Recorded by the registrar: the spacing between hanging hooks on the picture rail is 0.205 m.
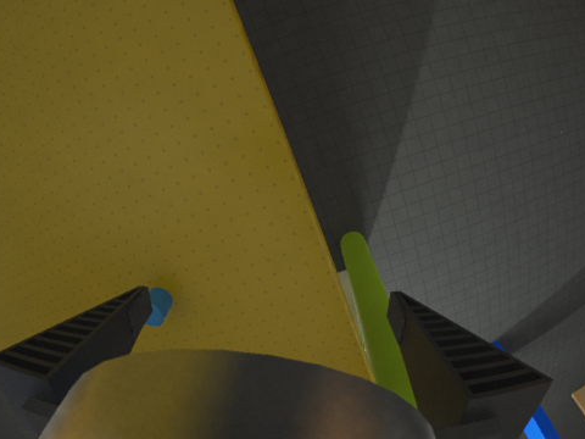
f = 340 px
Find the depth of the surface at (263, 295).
approx. 0.296 m
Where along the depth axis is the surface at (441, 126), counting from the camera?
approx. 1.048 m
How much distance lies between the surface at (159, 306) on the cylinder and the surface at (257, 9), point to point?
approx. 0.997 m
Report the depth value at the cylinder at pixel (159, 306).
approx. 0.274 m
